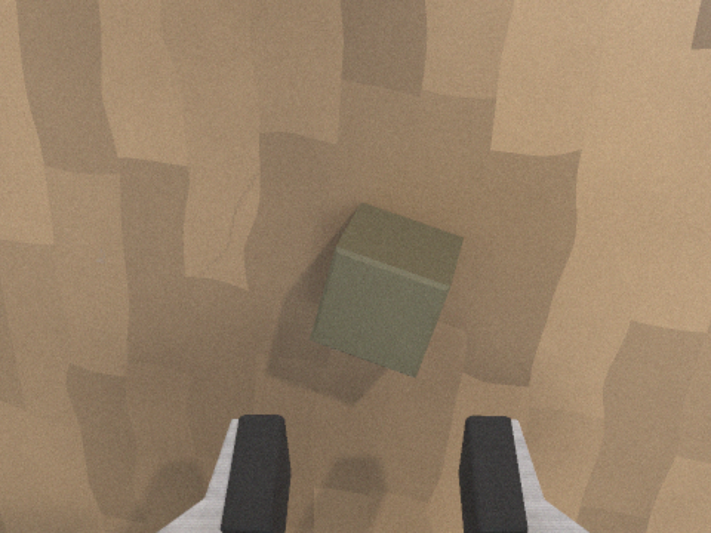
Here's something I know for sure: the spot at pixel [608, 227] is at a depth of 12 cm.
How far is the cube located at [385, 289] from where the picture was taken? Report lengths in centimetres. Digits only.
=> 11.4
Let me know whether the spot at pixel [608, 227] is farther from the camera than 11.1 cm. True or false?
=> true
